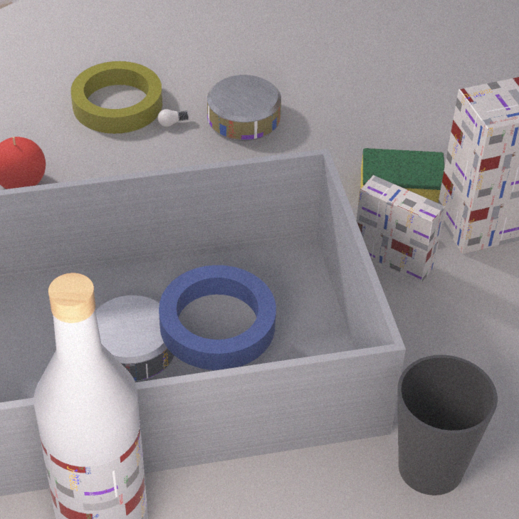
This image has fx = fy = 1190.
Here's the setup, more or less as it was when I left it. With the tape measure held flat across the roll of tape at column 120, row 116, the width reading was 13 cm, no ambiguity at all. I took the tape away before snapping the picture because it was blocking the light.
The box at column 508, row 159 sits 143.1 cm from the camera.
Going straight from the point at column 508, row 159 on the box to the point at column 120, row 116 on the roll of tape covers 55.4 cm.
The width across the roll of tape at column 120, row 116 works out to 13 cm.
